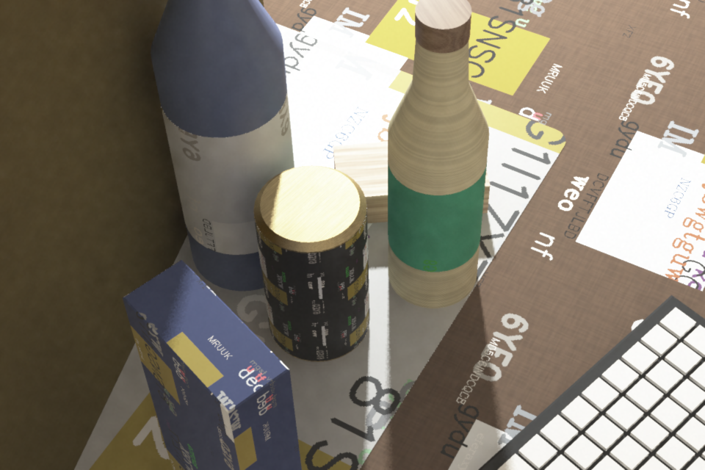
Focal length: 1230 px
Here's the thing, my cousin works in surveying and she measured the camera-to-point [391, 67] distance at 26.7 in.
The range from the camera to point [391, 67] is 26.7 in.
